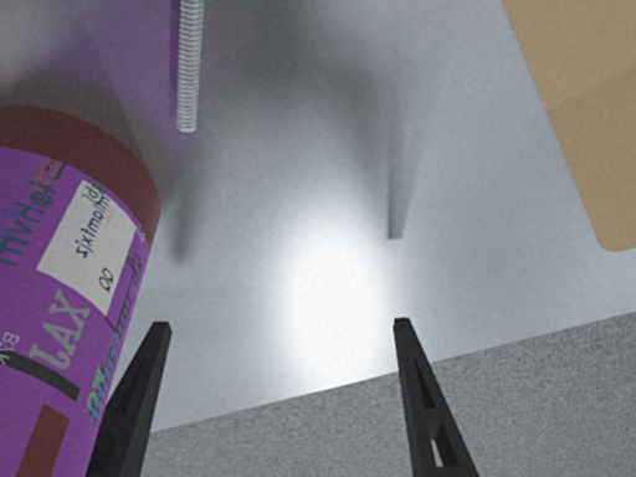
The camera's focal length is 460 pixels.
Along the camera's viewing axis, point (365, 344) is 16 cm out.
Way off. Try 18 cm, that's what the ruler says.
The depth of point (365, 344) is 18 cm.
